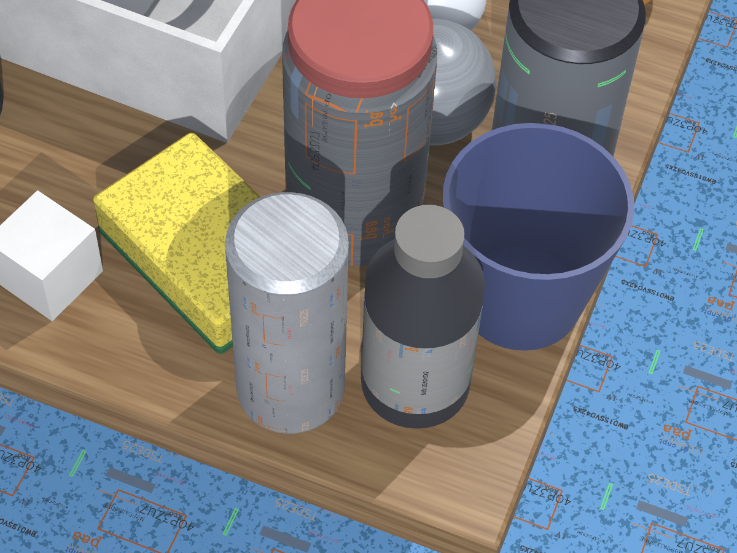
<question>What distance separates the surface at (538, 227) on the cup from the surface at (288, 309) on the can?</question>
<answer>The surface at (538, 227) on the cup and the surface at (288, 309) on the can are 19.3 cm apart.</answer>
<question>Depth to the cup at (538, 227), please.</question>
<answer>The cup at (538, 227) is at a depth of 89.1 cm.</answer>
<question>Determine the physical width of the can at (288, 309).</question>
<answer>Width-wise, the can at (288, 309) comes in at 5.2 cm.</answer>
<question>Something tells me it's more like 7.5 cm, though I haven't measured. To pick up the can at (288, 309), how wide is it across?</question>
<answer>Measured across, the can at (288, 309) comes to 5.2 cm.</answer>
